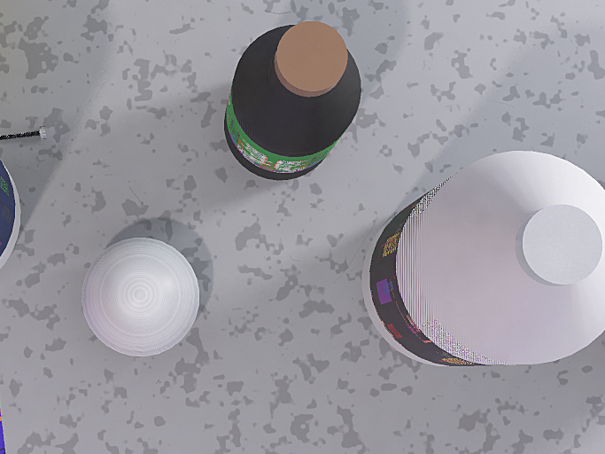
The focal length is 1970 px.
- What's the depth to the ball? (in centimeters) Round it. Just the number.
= 98
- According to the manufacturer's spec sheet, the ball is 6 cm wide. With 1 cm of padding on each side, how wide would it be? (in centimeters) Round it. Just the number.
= 8
